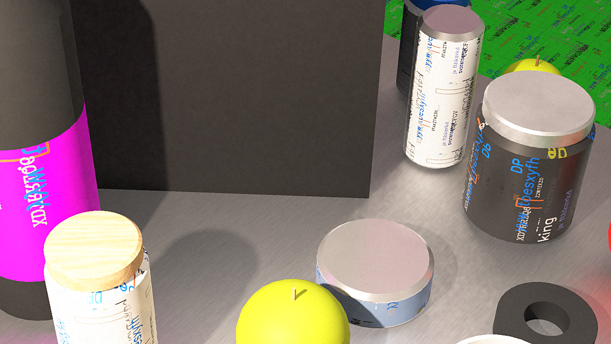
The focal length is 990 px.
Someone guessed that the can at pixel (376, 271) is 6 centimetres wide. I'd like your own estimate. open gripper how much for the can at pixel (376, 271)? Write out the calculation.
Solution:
Depth ≈ 70.2 cm
Opposite edges: (316, 266), (432, 280)
Size in the image = √((432 - 316)² + (280 - 266)²) = 117 px
Real size = depth × size in the image / focal length = 70.2 × 117 / 990 = 8.3 cm
